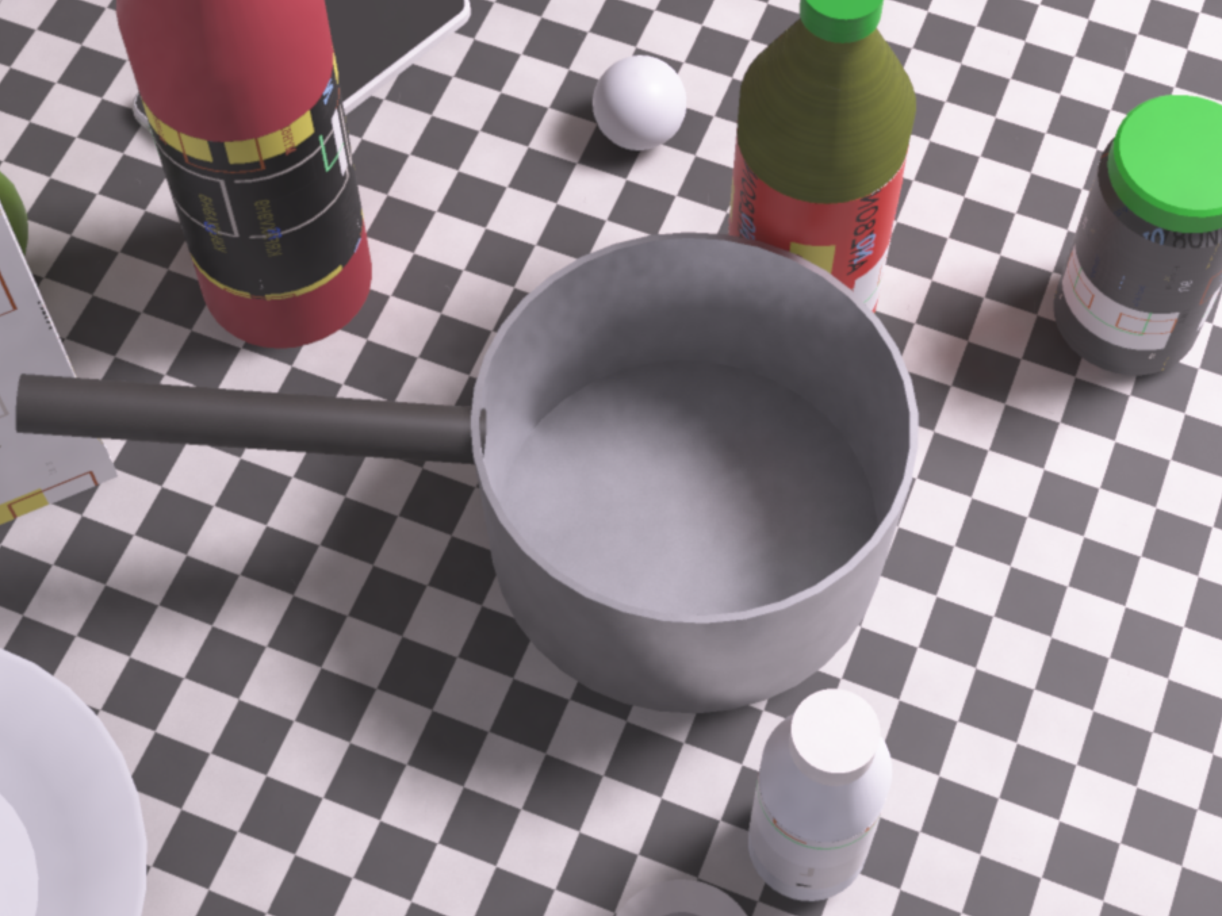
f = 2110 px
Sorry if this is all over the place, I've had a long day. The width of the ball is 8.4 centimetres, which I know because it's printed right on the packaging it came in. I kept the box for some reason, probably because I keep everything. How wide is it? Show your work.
Physical size ~ 8.4 cm (given)
Answer: 8.4 cm
